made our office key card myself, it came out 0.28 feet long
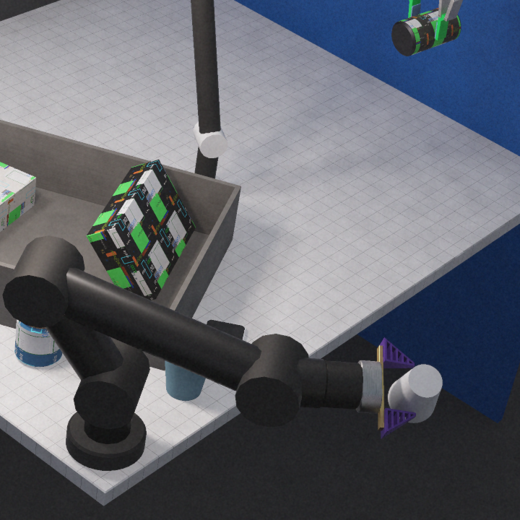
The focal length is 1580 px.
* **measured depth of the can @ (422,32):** 9 feet
